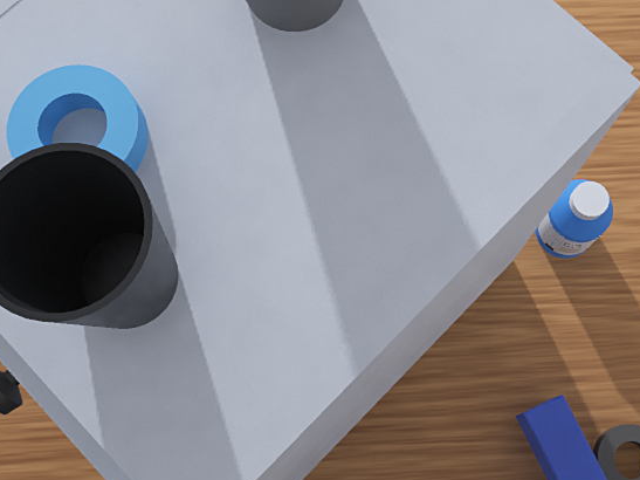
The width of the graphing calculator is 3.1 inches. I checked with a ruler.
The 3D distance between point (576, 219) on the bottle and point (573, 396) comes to 6.6 inches.
